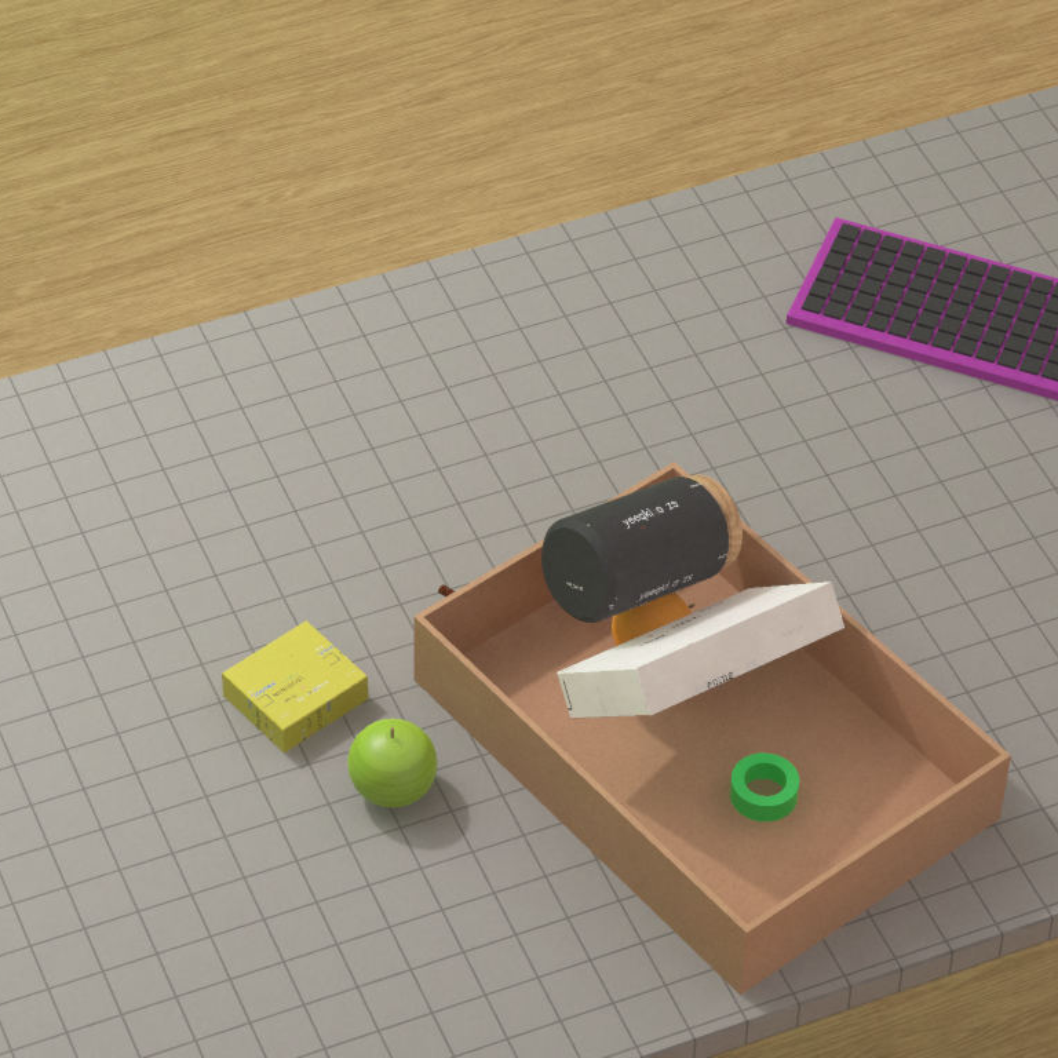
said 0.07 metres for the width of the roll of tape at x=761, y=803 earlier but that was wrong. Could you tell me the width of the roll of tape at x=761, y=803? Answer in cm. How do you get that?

Depth: about 296.8 cm
Endpoints: (730, 787), (798, 787)
Span in pixels = 798 - 730 = 68 px
Focal length: about 3970 px
Physical span = depth * span in pixels / focal length = 296.8 * 68 / 3970 = 5.1 cm
